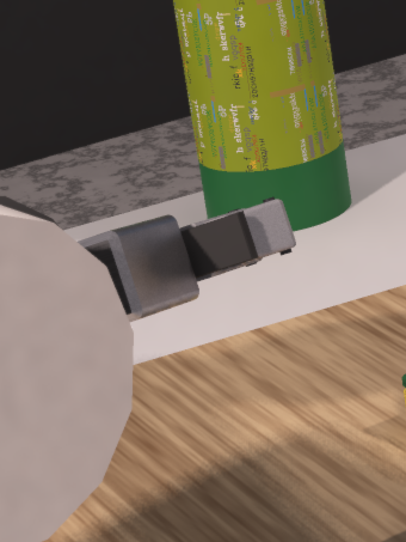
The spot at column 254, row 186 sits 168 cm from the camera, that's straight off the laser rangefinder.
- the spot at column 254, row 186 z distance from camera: 168 cm
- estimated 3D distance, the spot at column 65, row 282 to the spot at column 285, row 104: 81 cm
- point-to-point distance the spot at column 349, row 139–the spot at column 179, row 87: 34 cm
